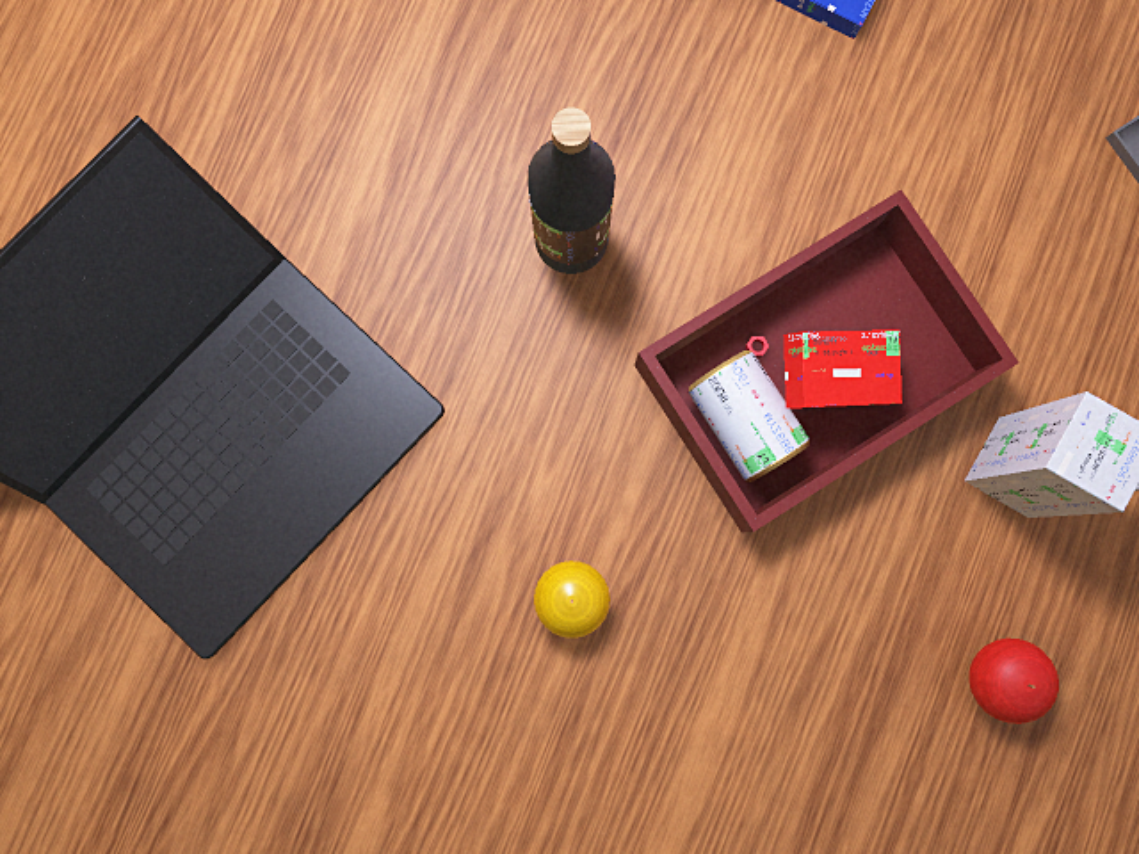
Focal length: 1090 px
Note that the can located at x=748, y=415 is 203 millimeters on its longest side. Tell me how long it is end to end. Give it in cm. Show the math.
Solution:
Physical span = 20.3 cm (your figure)
No estimate is needed, so the answer is 20.3 cm.
